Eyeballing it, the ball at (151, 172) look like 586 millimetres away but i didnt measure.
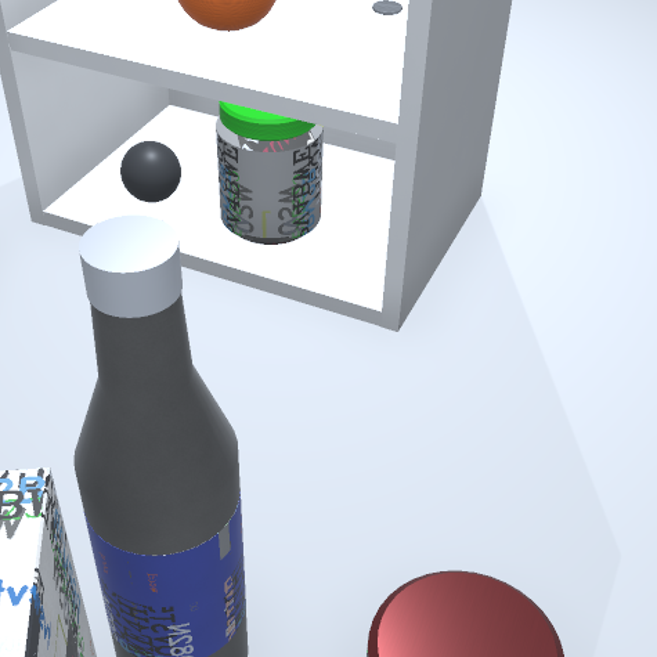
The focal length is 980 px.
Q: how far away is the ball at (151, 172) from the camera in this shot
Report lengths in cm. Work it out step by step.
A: True size ≈ 4.1 cm
Opposite edges: (121, 171), (180, 171)
Apparent size = 180 - 121 = 59 px
Depth = focal length * true size / apparent size = 980 * 4.1 / 59 = 68.1 cm
